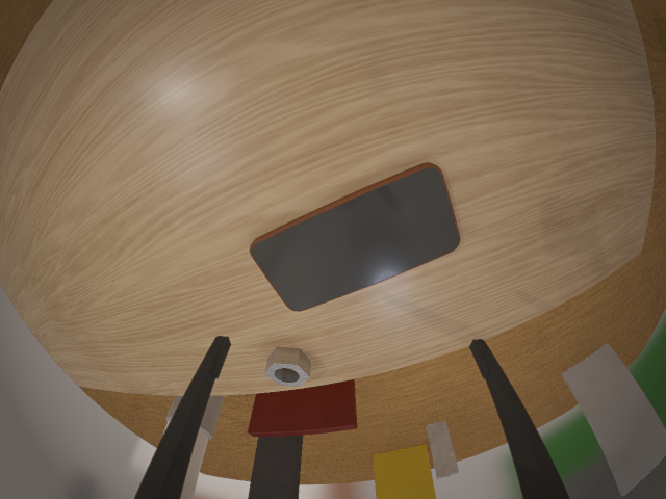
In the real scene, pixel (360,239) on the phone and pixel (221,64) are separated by 15 cm, point to point.
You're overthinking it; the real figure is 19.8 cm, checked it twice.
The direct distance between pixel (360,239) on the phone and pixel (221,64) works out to 19.8 cm.
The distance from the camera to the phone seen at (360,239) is 22.8 cm.
